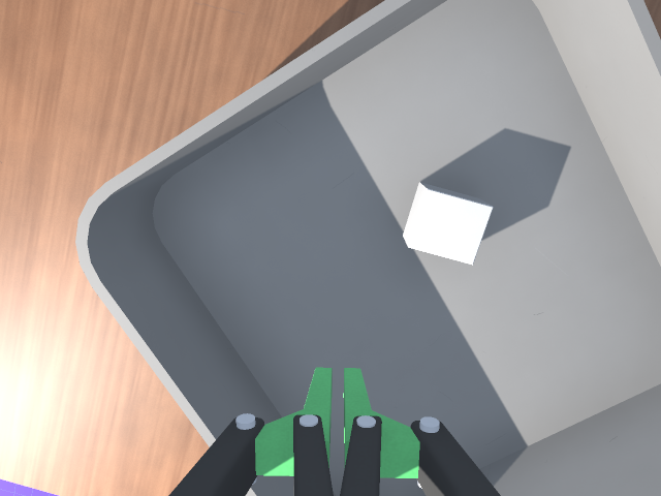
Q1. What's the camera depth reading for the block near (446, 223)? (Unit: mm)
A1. ~262 millimeters

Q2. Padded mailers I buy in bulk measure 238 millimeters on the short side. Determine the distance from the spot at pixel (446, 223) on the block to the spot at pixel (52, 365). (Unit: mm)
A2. ~266 millimeters

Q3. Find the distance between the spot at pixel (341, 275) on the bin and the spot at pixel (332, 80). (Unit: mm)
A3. ~112 millimeters

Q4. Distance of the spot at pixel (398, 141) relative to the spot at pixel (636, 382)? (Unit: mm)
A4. ~210 millimeters

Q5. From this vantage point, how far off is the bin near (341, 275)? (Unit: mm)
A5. ~303 millimeters

